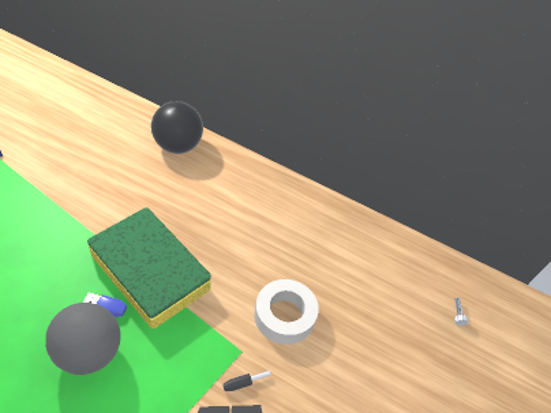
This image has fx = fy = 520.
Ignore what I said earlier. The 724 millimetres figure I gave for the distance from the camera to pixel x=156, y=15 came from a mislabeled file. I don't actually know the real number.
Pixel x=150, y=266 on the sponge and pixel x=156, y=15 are 538 millimetres apart.
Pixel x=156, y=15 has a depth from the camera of 852 millimetres.
